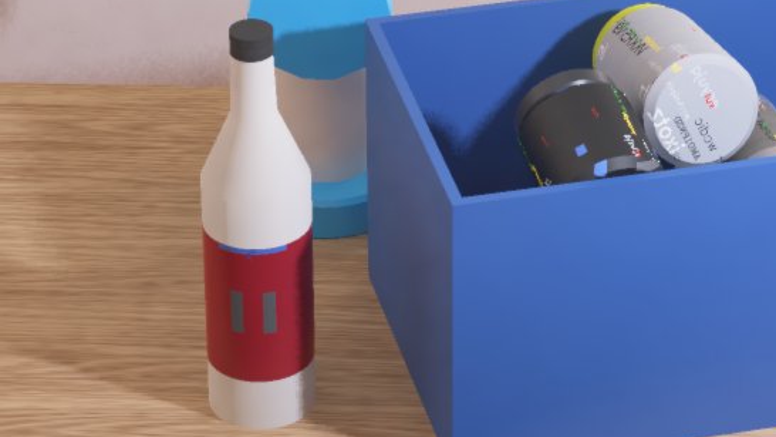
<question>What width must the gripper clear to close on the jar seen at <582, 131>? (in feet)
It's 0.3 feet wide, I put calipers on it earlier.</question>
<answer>0.3</answer>
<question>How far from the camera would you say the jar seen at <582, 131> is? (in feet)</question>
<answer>9.7</answer>
